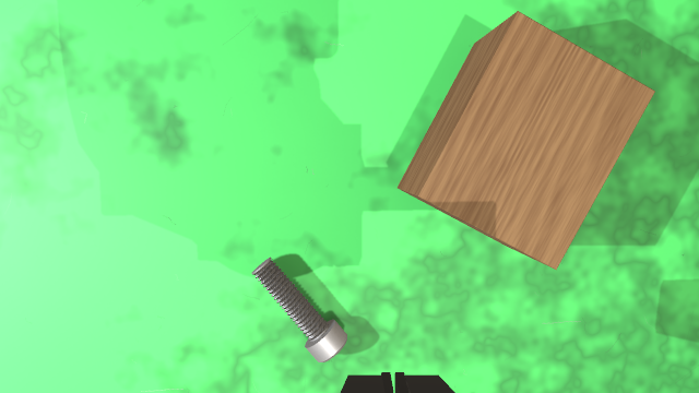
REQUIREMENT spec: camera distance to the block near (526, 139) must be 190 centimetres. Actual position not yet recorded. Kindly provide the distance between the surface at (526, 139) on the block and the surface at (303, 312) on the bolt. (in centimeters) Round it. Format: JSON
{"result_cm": 10}
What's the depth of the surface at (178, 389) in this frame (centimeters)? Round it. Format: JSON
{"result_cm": 20}
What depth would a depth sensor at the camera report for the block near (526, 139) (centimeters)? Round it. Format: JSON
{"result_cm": 15}
